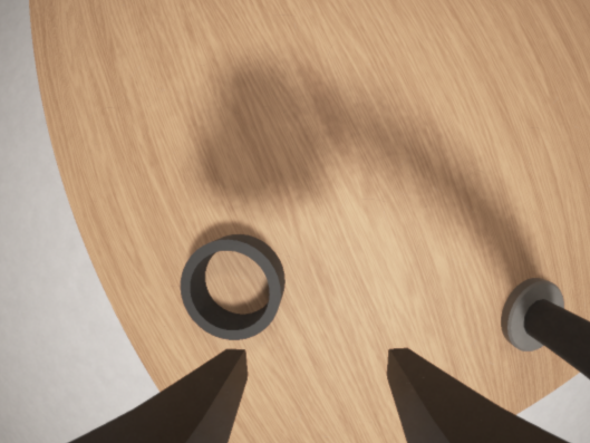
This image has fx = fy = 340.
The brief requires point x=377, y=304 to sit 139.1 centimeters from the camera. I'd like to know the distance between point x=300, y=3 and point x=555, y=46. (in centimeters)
approx. 33.2 centimeters
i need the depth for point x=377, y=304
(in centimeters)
approx. 34 centimeters
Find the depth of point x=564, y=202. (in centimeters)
approx. 31.8 centimeters
